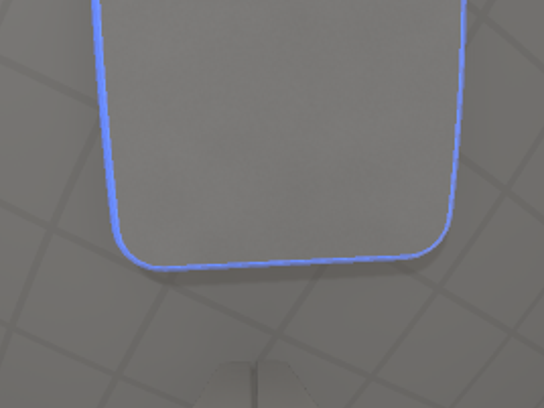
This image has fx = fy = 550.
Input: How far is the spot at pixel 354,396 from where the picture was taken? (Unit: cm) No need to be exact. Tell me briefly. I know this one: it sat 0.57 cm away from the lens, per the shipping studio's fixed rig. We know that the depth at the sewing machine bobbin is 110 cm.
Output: About 14 cm, going by the photo. Is 0.57 cm a typo?
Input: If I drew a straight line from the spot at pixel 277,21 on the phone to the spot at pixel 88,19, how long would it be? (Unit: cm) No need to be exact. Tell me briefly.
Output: Straight line: 4 cm.
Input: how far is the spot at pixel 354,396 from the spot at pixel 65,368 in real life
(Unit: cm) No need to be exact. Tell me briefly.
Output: My estimate is 8 cm.
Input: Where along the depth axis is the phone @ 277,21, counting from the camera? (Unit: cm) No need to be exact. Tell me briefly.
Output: I'd estimate 10 cm.
